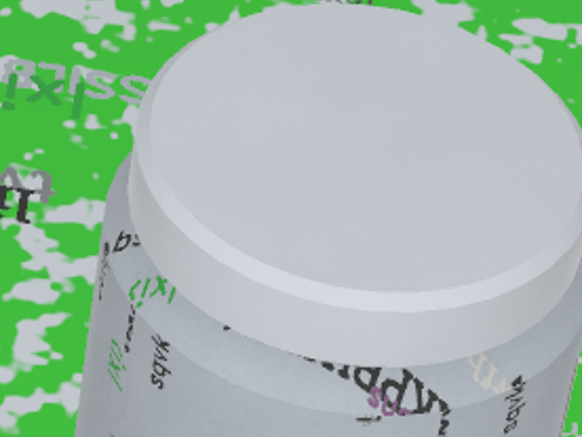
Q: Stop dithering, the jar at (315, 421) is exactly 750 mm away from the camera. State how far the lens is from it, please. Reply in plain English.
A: It's 750 mm away.
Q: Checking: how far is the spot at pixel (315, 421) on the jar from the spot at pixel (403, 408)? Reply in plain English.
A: Straight line: 13 mm.
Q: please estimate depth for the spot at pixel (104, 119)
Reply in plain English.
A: The depth is 966 mm.
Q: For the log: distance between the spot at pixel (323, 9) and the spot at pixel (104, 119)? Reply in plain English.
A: I get 184 mm.
